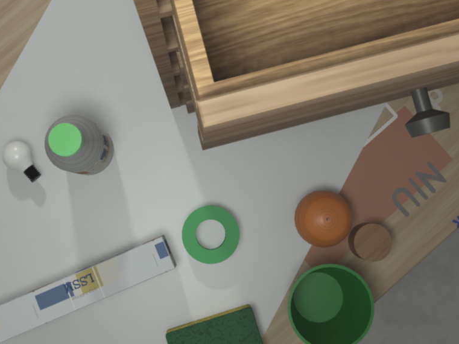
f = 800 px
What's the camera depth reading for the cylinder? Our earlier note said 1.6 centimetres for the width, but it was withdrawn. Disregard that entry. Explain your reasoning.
True span ≈ 4.4 cm
Opposite edges: (349, 234), (390, 248)
Span in the image = √((390 − 349)² + (248 − 234)²) = 43 px
Distance from the camera = focal length × true span ÷ span in the image = 800 × 4.4 ÷ 43 = 81.9 cm
